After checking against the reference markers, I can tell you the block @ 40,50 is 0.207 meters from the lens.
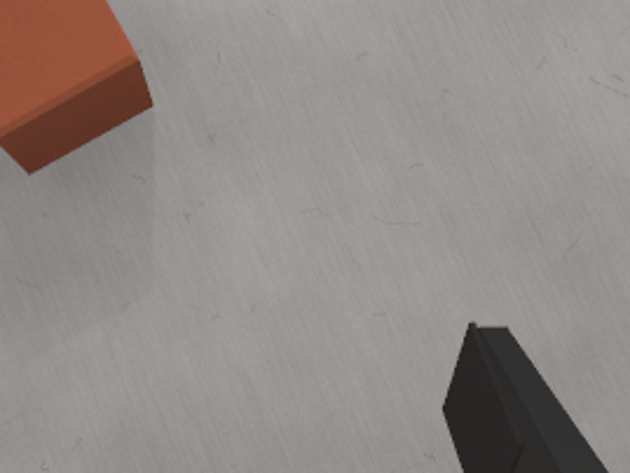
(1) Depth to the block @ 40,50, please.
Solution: It's 0.207 meters away.
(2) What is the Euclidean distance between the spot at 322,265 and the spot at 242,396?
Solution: 0.04 meters
